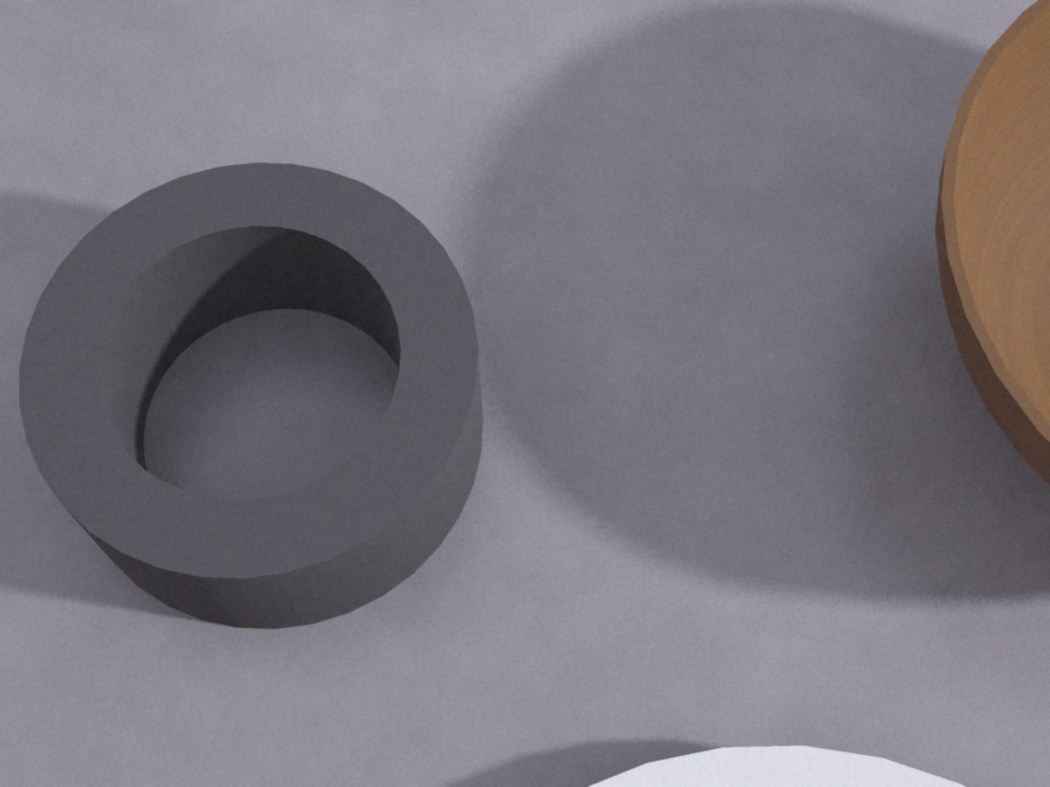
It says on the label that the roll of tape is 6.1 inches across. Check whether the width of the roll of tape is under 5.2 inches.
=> Nope.
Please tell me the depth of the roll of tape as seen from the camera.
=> 21.1 inches.
